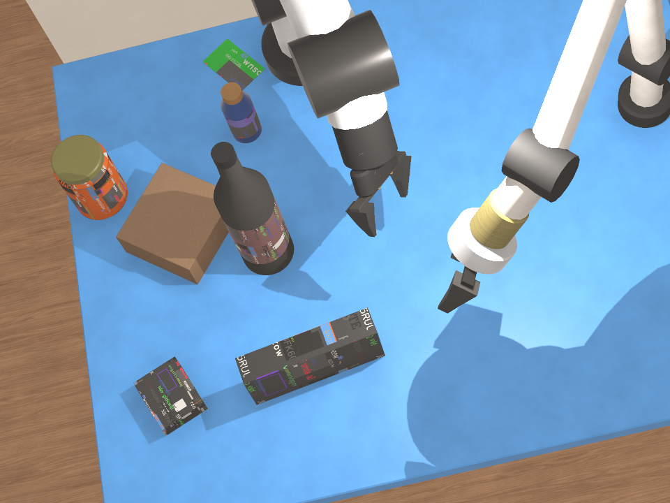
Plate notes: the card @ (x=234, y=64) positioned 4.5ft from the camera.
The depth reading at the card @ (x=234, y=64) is 4.5ft.
